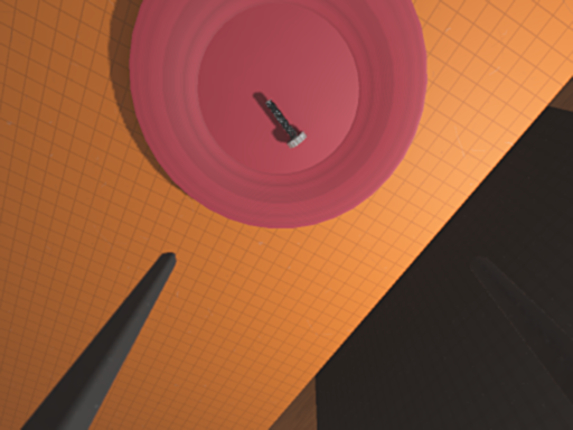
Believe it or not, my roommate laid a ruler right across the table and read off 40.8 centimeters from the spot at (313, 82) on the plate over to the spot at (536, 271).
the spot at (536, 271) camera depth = 44.3 centimeters
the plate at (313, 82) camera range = 22.9 centimeters
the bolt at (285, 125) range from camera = 23.2 centimeters
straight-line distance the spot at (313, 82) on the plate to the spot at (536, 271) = 40.8 centimeters
